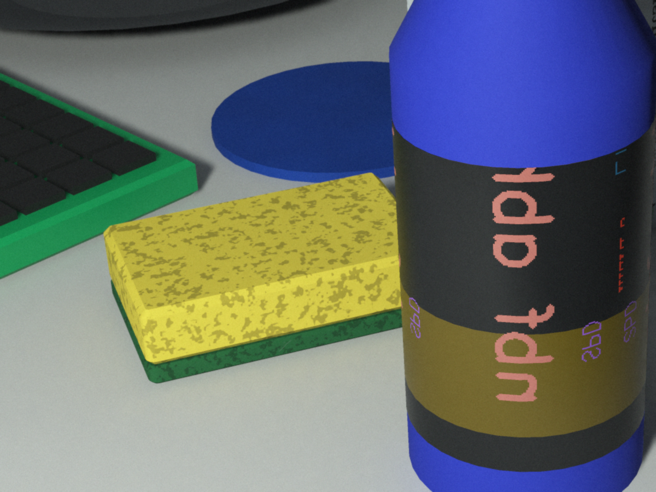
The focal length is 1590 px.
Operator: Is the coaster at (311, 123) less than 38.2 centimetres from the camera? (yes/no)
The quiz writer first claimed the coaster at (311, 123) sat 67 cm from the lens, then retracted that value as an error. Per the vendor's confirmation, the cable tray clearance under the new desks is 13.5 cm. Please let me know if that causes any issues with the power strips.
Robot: No
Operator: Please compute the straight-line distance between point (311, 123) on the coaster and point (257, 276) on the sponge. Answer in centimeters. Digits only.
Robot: 15.1
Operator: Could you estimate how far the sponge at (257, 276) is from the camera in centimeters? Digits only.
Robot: 46
